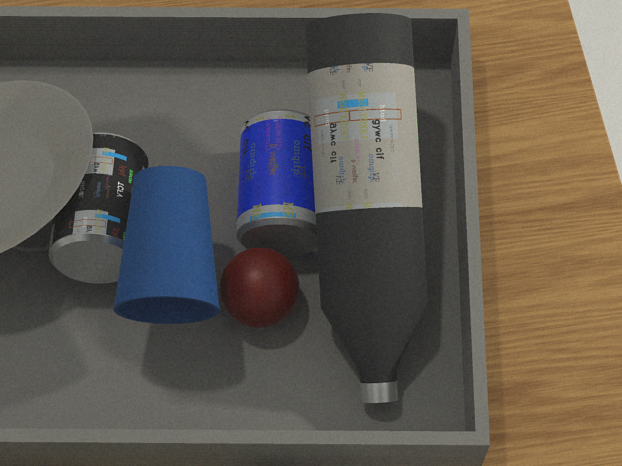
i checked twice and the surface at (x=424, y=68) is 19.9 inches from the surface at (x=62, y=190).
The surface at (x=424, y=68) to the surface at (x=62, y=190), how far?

19.9 inches

